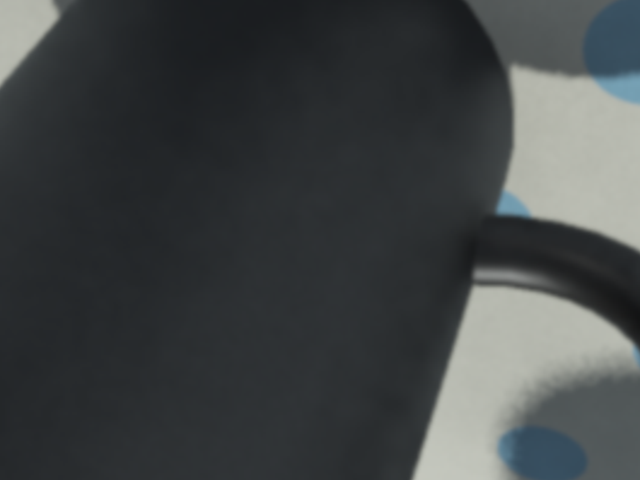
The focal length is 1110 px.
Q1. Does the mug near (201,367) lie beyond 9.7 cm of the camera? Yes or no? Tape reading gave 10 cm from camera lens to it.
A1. yes

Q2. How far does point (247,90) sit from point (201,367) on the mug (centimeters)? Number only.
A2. 3.8

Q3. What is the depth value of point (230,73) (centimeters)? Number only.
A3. 12.6

